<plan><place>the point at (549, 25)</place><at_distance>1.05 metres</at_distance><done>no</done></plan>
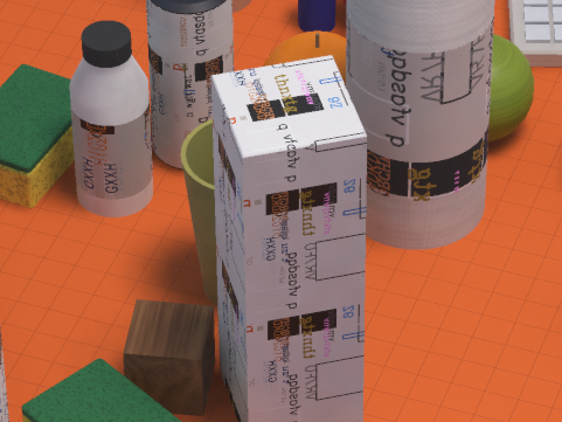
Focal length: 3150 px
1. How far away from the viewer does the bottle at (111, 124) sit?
1.92 metres.
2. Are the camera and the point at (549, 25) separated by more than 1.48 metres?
Yes.
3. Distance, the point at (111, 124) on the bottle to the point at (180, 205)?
0.09 metres.
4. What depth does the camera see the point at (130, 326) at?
1.83 metres.
